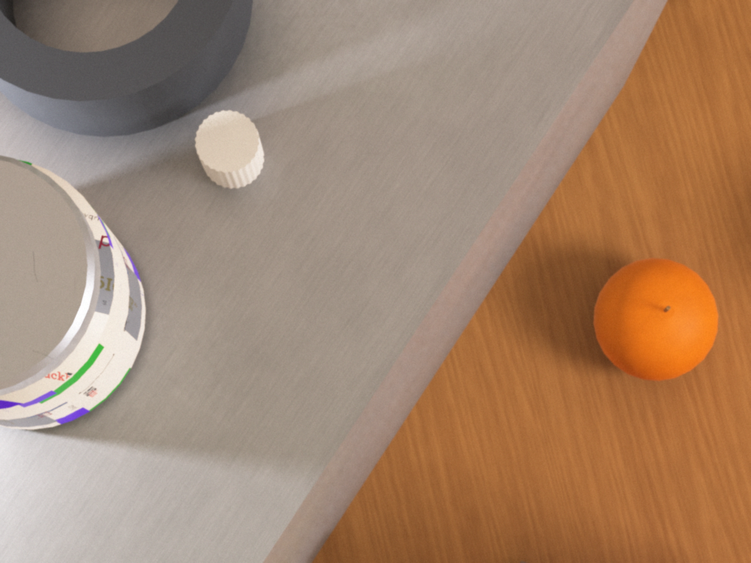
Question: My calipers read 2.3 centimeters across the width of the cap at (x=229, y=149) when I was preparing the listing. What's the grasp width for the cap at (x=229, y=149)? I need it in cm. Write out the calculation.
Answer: Real size ~ 2.3 cm (given)
So the width is 2.3 cm.
